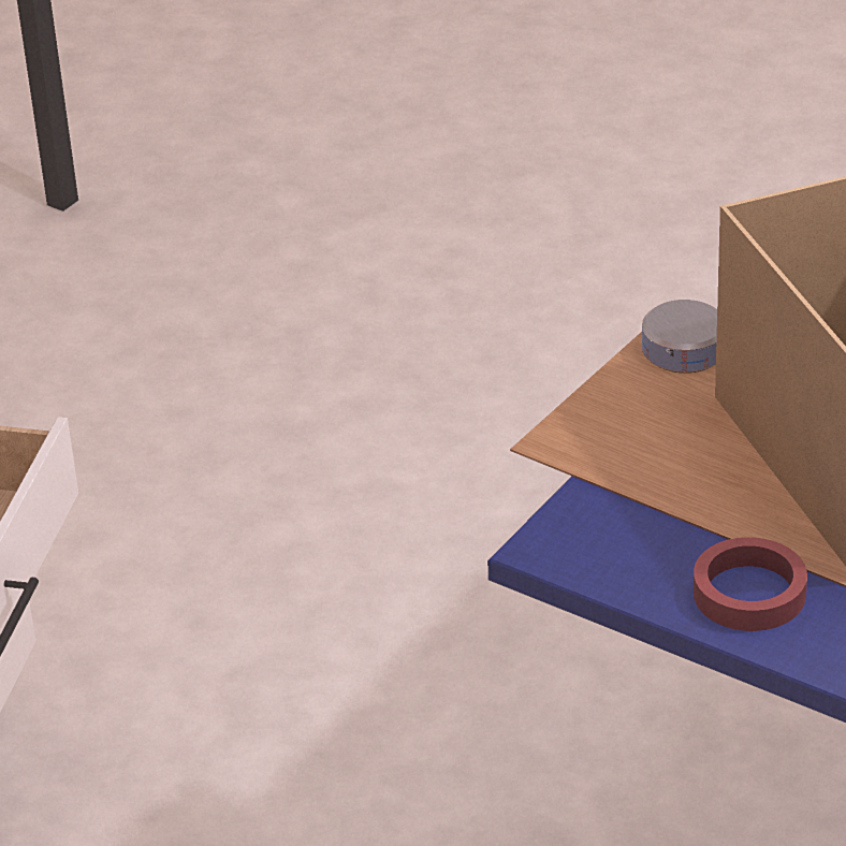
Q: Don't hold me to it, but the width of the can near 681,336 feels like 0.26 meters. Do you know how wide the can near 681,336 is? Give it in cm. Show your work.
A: Depth ≈ 270.0 cm
Opposite edges: (642, 336), (716, 336)
Size in pixels = 716 - 642 = 74 px
Focal length ≈ 2750 px
Actual size = depth × size in pixels / focal length = 270.0 × 74 / 2750 = 7.3 cm
